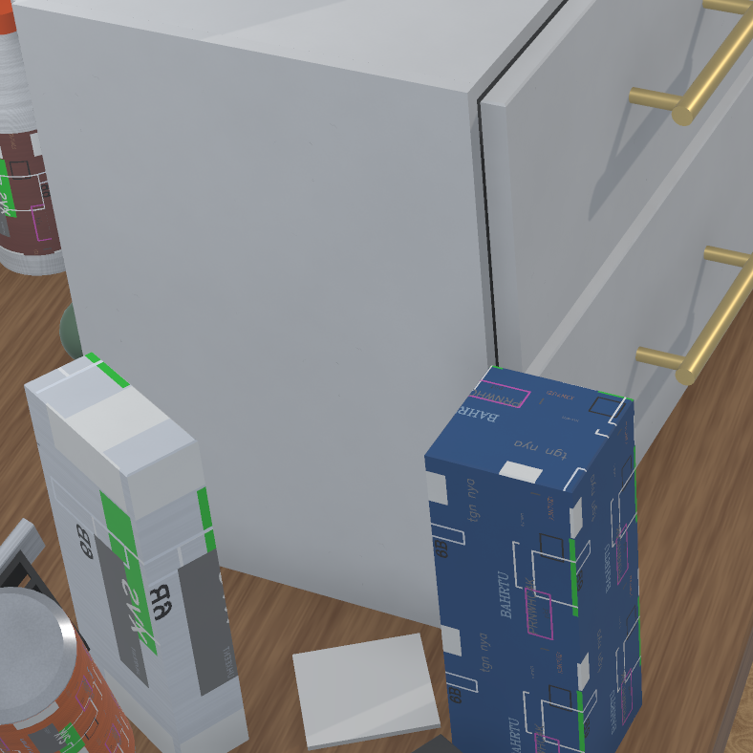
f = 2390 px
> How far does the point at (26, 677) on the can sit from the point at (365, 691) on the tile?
32.9cm.
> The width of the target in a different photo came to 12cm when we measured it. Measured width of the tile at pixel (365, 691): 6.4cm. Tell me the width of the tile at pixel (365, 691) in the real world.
6.4cm.
